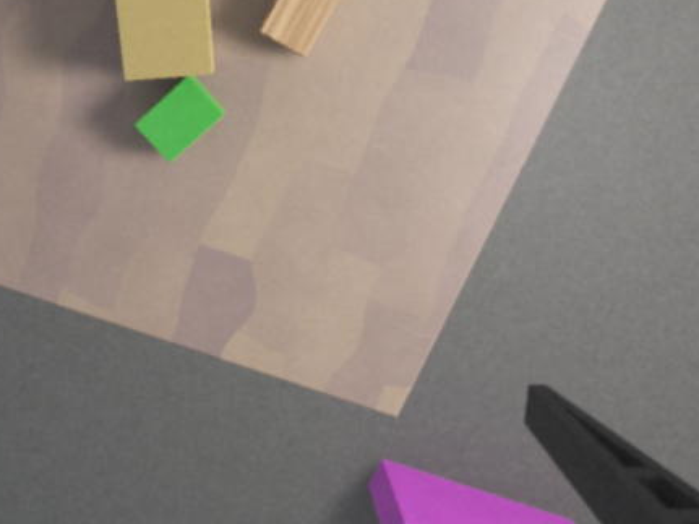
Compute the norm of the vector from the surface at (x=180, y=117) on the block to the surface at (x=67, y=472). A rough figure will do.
about 140 cm

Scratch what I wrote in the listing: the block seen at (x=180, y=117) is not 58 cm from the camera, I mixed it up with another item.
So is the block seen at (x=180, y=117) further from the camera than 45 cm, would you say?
no

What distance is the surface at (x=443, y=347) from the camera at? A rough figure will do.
about 151 cm

